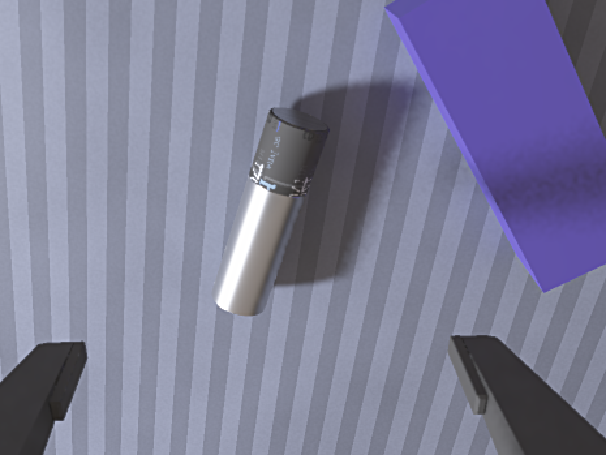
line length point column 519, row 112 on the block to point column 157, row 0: 80 millimeters
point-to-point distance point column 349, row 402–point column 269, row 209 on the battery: 73 millimeters
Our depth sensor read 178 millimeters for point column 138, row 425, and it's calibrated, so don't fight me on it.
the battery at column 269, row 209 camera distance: 135 millimeters
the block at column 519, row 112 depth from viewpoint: 123 millimeters
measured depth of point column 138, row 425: 178 millimeters
